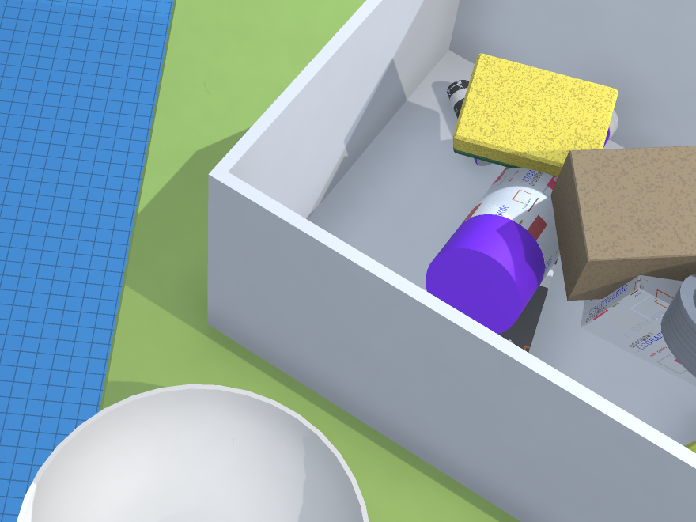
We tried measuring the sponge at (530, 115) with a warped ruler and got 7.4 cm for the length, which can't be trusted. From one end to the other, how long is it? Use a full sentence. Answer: The true length of the sponge at (530, 115), not its pixel size, is 9 cm.
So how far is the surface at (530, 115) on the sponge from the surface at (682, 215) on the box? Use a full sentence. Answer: The 3D distance between the surface at (530, 115) on the sponge and the surface at (682, 215) on the box comes to 12.1 cm.
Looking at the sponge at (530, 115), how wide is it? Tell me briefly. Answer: The true width of the sponge at (530, 115) is 6.3 cm.
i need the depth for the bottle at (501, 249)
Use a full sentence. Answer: Along the camera's viewing axis, the bottle at (501, 249) is 83.1 cm out.
